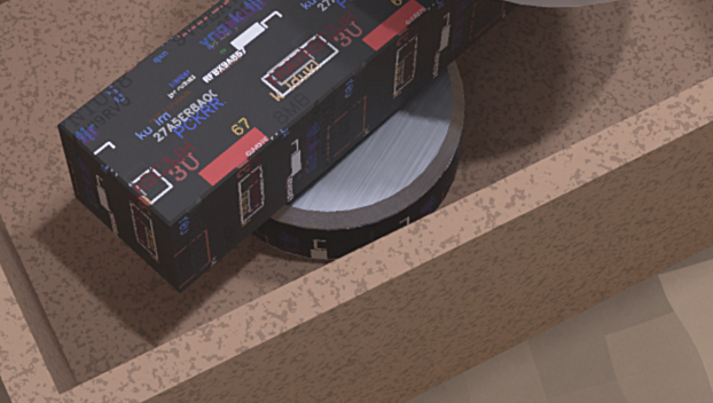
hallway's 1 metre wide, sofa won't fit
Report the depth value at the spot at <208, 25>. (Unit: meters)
0.446 metres
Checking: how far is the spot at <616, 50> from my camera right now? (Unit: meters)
0.534 metres
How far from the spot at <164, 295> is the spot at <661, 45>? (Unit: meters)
0.189 metres
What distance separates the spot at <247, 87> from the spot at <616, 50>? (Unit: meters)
0.156 metres
